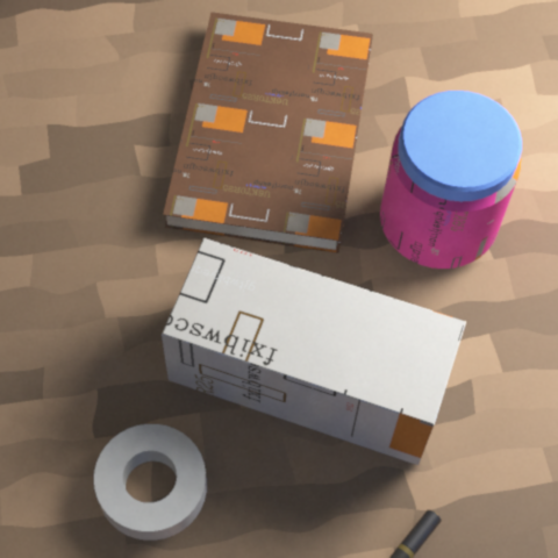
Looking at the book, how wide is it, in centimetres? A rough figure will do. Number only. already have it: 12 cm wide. 12
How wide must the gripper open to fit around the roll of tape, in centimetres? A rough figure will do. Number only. 7
